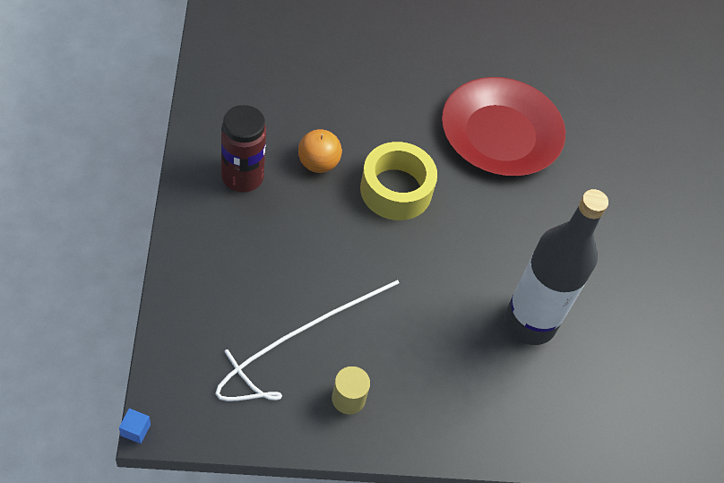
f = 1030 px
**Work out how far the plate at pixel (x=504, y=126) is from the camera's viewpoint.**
Somewhere near 1.62 m.

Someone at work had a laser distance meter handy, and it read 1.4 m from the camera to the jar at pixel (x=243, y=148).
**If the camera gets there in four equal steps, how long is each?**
Going by the figure you gave, it's 0.35 m.

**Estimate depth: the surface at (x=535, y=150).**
Depth: 1.59 m.

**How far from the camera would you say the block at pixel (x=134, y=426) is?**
1.26 m.

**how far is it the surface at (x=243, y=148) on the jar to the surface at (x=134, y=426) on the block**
0.4 m

